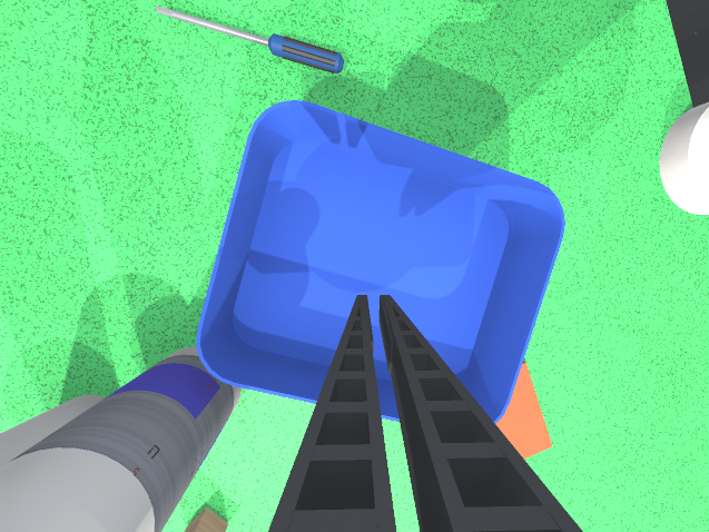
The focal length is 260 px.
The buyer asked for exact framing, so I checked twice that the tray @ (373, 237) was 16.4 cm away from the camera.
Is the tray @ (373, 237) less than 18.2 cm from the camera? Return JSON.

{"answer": true}

